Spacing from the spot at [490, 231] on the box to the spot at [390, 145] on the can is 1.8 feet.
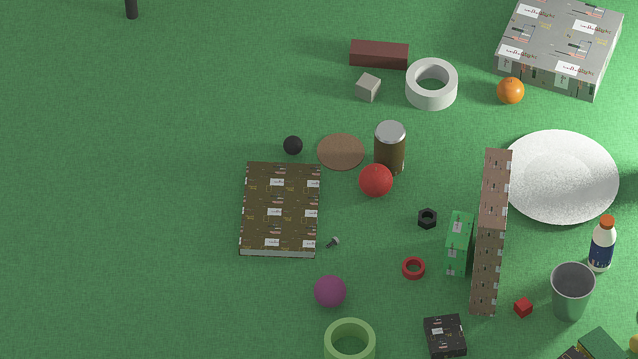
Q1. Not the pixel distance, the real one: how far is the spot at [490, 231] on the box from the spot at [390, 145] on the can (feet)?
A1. 1.8 feet.

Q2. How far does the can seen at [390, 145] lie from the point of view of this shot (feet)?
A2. About 17.2 feet.

